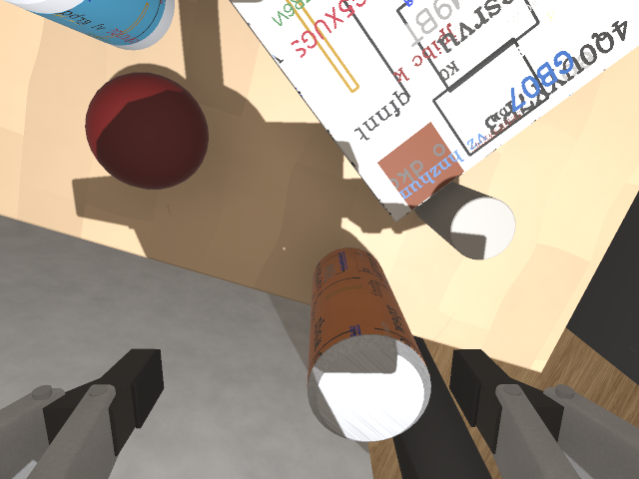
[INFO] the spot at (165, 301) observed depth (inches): 35.8
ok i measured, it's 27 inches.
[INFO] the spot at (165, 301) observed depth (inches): 27
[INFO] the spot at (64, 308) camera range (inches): 22.9
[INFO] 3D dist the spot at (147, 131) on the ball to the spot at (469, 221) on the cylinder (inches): 5.1
